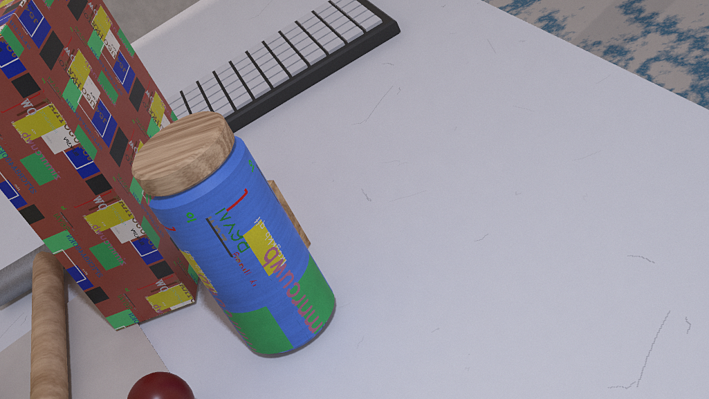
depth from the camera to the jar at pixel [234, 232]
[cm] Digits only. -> 46.7
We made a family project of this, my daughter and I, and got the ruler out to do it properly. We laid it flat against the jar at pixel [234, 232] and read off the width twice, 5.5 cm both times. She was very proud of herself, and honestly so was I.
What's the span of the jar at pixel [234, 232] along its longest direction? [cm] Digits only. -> 13.4
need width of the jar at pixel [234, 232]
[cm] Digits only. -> 5.5
